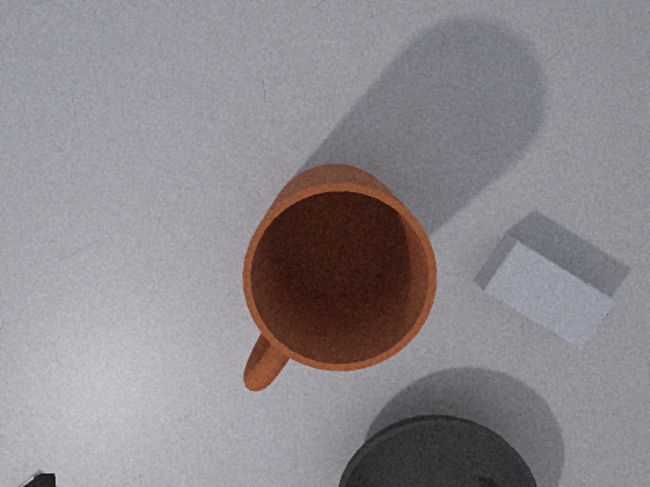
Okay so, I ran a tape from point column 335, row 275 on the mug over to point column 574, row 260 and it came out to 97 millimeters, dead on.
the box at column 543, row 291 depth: 244 millimeters
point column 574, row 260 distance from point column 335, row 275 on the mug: 97 millimeters
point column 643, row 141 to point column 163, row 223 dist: 193 millimeters
